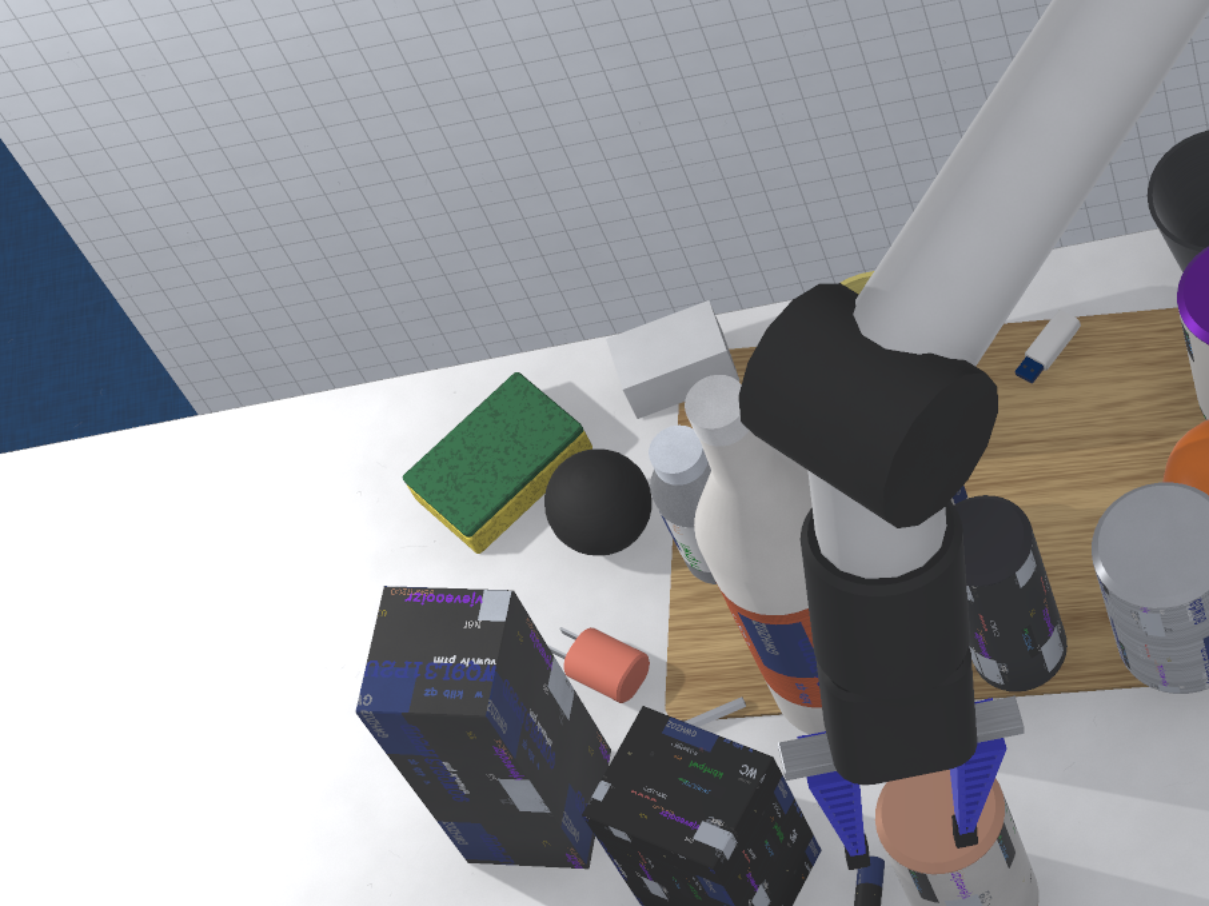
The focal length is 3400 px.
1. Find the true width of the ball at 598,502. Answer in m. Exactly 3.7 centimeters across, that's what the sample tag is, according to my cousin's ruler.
I'd put it at 0.06 meters.
